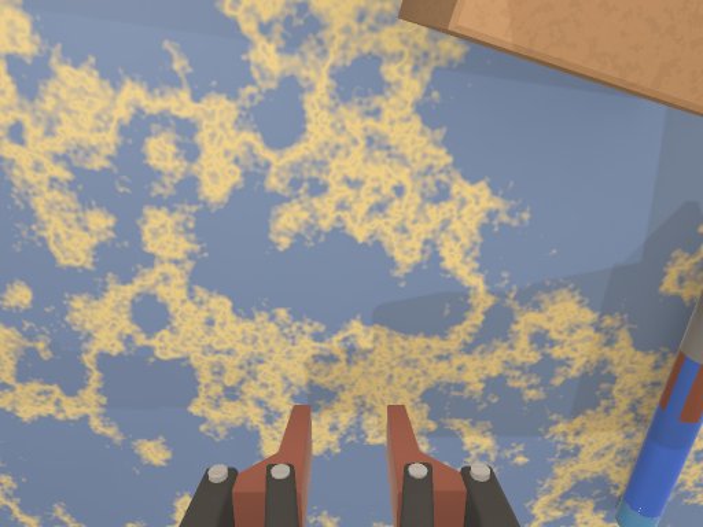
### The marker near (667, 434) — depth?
169 mm.

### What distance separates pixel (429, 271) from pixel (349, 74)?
60 mm.

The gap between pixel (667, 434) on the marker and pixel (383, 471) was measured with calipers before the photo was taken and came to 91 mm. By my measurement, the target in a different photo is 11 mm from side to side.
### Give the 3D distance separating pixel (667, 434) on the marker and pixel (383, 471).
91 mm.

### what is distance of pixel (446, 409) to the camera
167 mm.

